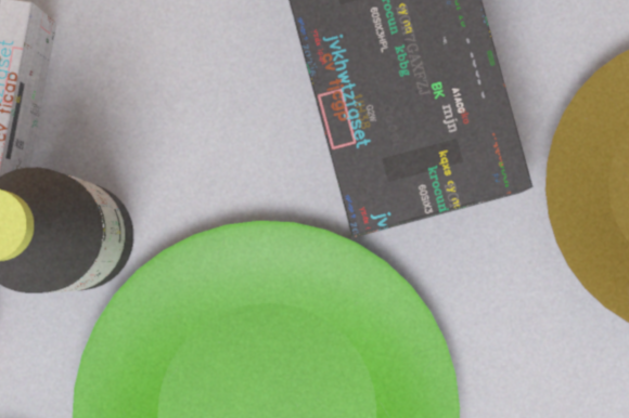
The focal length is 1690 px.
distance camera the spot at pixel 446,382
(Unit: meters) 0.913 m
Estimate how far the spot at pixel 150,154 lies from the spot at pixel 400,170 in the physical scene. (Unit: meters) 0.153 m
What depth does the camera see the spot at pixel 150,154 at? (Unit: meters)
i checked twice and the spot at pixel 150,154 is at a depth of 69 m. I think there's been a mix-up: it looks like 0.938 m, not 69 m.
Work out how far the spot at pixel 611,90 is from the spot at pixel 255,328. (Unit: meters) 0.235 m
